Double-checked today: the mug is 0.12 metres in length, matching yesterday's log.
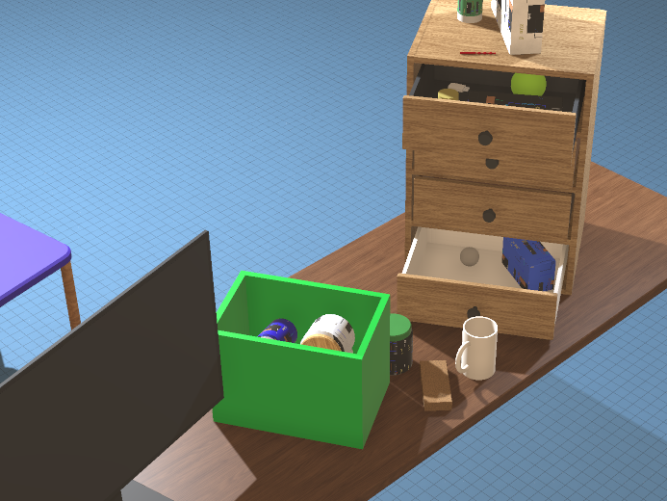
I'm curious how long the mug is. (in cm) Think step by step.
True size = 12.0 cm (as stated)
Answer: 12.0 cm
